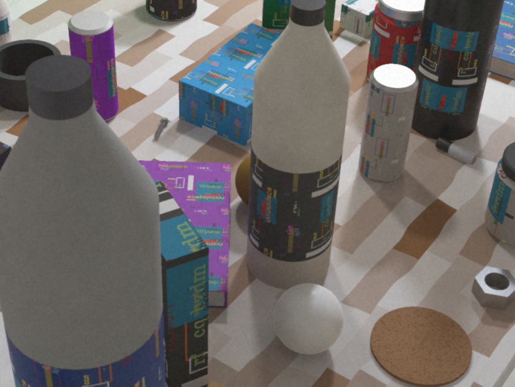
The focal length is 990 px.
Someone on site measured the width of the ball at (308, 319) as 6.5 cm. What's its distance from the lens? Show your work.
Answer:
Real size: about 6.5 cm (given)
Edges: (273, 318), (343, 318)
Size in pixels = 343 - 273 = 70 px
Depth = focal length * real size / size in pixels = 990 * 6.5 / 70 = 91.9 cm
